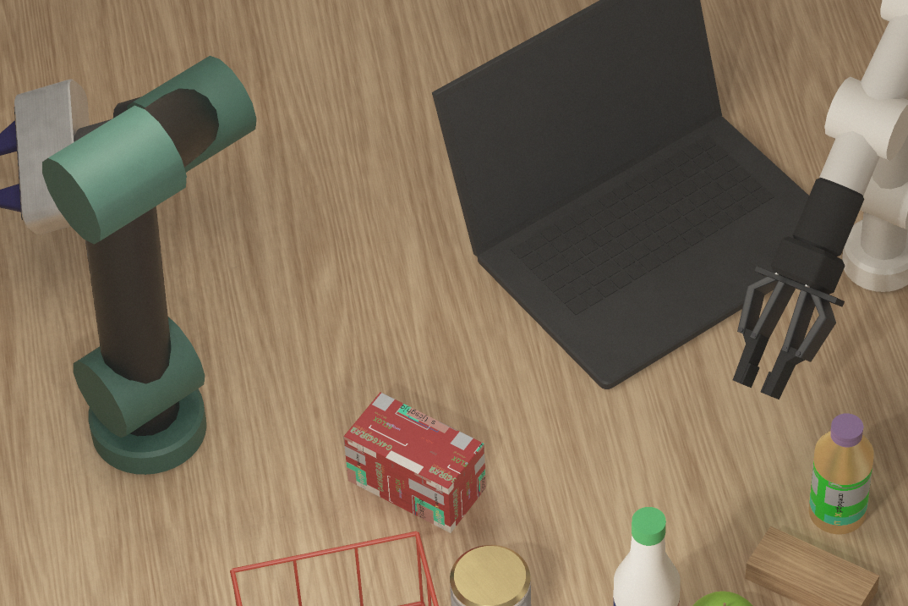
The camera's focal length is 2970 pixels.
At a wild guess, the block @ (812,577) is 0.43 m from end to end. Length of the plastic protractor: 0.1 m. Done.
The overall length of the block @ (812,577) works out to 0.12 m.
